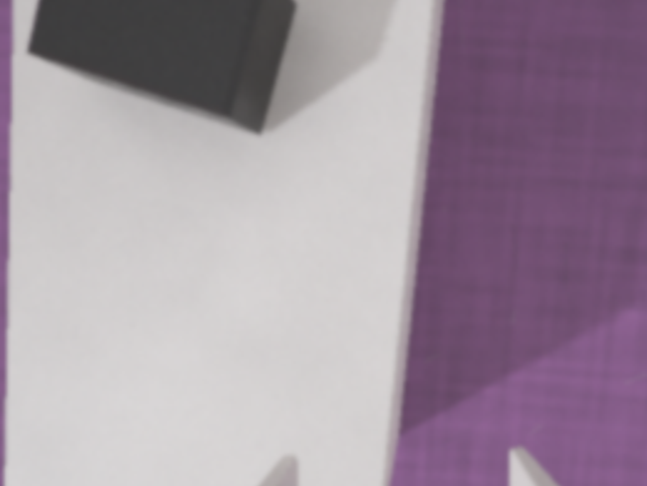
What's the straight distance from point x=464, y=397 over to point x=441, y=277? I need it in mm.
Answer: Around 46 mm, point to point.
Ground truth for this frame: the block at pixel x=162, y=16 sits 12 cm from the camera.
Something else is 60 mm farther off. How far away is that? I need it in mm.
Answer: That comes to 180 mm.
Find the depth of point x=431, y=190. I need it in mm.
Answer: Depth: 205 mm.
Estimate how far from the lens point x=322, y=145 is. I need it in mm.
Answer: It's 138 mm away.
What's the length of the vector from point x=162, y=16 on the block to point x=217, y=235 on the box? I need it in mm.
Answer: 46 mm
